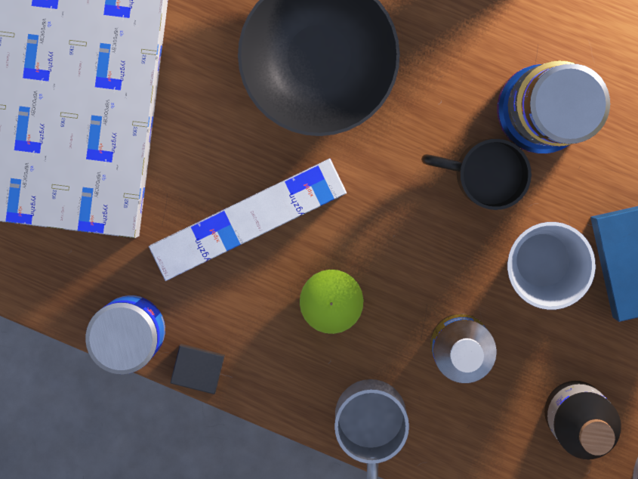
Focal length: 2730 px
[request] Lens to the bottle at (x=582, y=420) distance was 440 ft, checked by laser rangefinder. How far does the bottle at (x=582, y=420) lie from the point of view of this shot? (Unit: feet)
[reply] I think there's been a mix-up: it looks like 8 ft, not 440 ft.
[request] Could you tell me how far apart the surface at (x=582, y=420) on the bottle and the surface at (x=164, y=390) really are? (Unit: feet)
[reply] Roughly 4 ft in a straight line.
